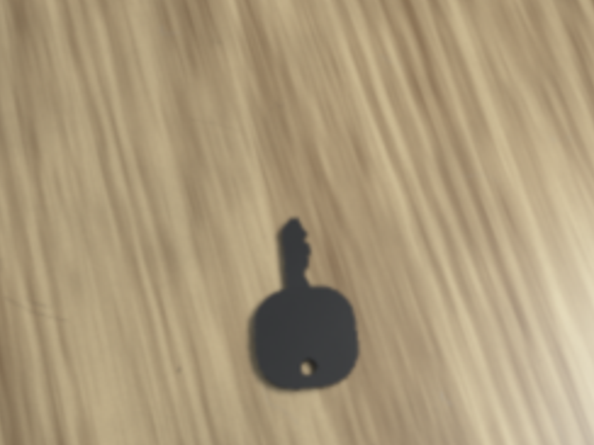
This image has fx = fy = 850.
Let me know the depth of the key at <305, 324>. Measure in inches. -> 8.3
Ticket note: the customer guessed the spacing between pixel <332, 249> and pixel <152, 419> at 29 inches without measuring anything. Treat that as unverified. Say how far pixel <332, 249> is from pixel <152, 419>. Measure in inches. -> 2.5
